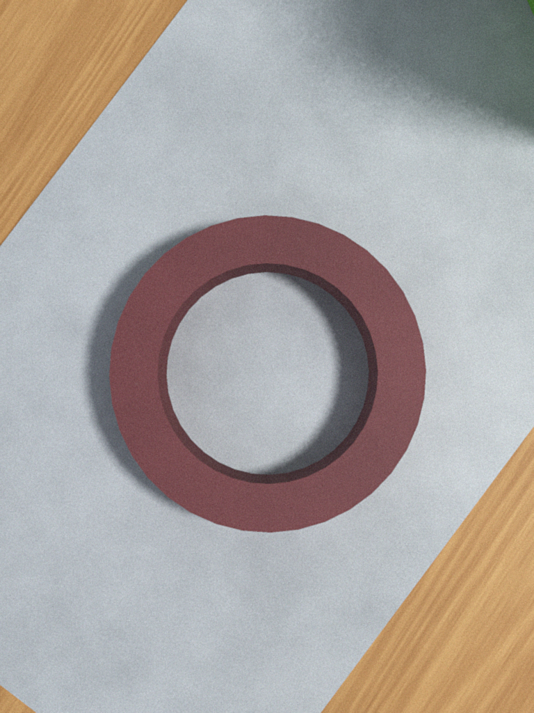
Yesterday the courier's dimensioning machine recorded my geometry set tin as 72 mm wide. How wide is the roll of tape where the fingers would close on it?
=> 109 mm
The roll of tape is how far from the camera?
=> 263 mm
